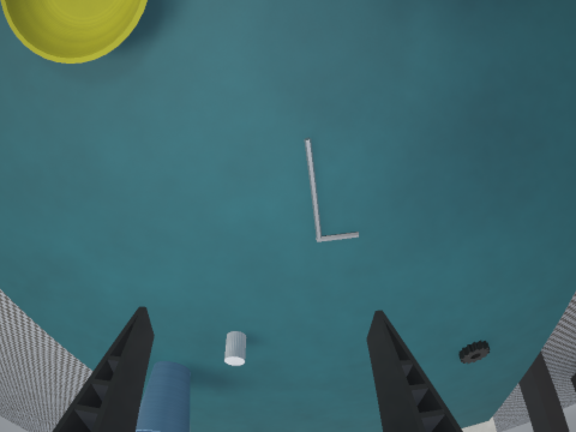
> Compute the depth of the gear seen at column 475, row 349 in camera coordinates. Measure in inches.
around 15.1 inches
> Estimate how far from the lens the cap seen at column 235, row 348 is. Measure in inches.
around 13.2 inches
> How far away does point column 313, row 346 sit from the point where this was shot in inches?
around 14.7 inches
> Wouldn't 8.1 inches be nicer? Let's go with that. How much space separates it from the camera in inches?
around 14.7 inches
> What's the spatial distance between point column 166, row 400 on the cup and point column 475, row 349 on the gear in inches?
around 14.4 inches
